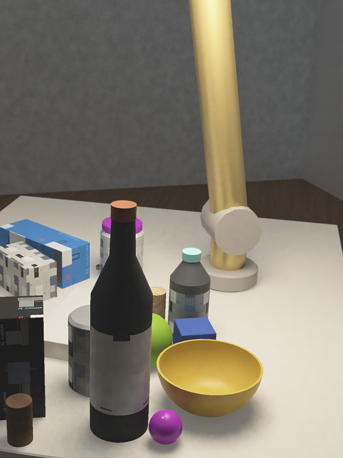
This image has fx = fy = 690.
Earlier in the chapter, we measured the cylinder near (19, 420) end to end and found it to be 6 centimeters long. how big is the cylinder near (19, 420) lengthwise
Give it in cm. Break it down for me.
Physical span ~ 6.0 cm (given)
Answer: 6.0 cm
